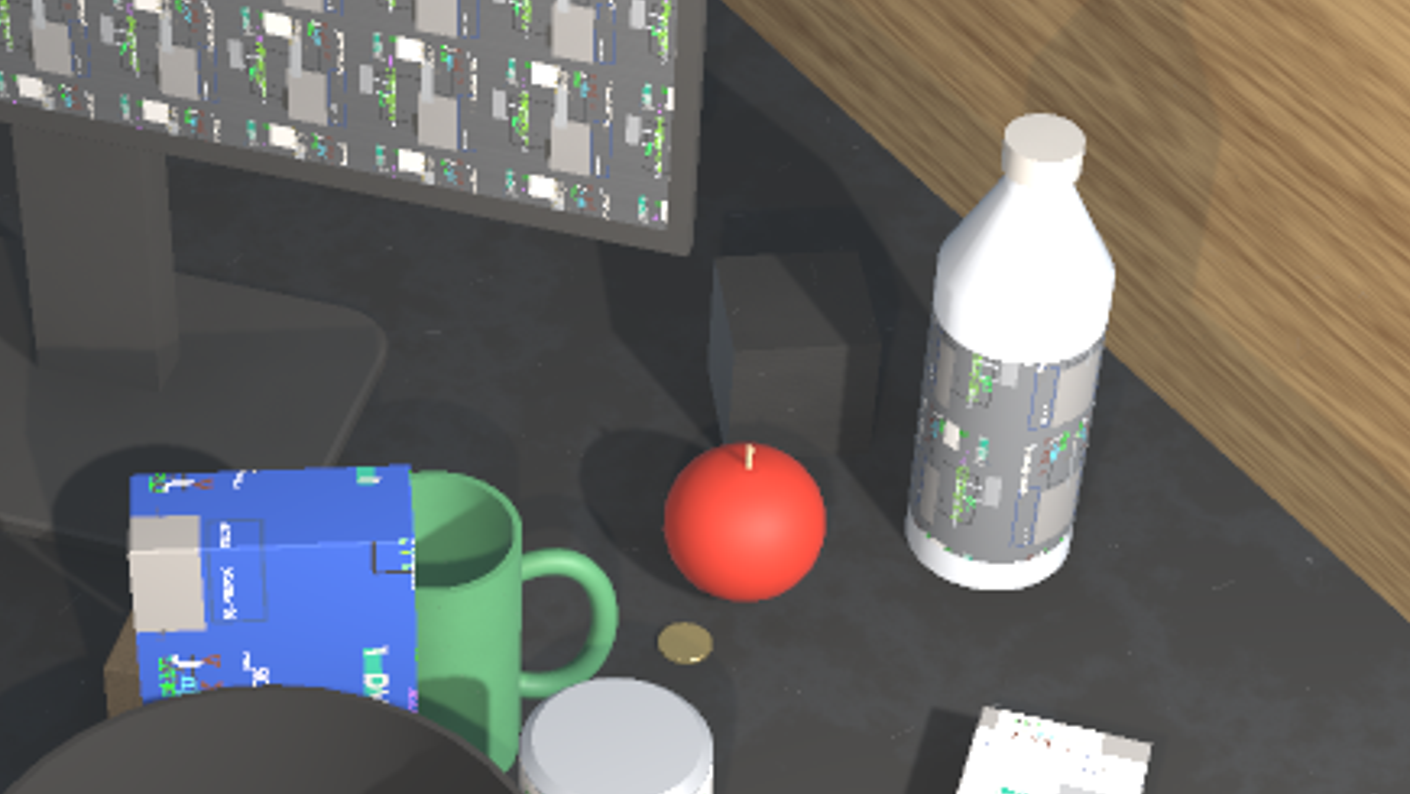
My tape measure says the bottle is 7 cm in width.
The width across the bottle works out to 7 cm.
